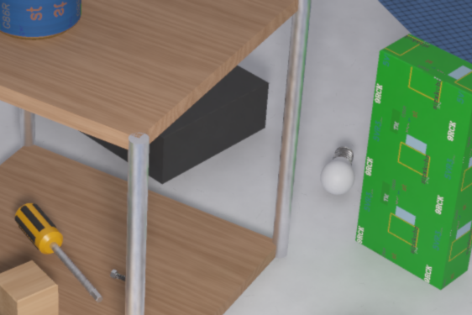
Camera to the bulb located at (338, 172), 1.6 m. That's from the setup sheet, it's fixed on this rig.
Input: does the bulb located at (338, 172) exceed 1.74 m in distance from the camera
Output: no
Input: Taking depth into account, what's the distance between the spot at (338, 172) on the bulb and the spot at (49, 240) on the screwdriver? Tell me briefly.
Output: I get 0.3 m.
